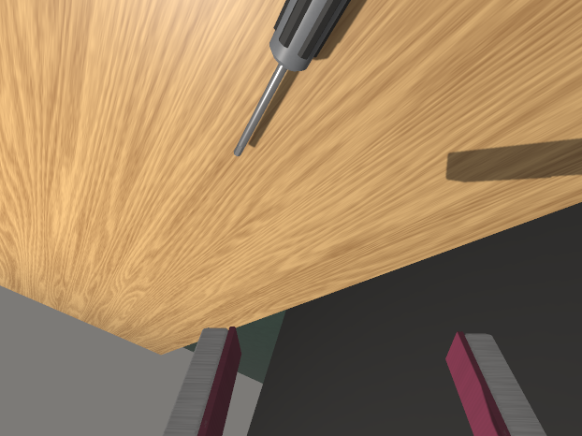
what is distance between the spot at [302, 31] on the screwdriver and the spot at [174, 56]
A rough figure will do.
9 centimeters
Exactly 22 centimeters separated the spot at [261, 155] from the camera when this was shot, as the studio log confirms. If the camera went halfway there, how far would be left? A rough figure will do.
11 centimeters
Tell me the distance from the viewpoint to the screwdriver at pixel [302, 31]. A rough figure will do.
13 centimeters
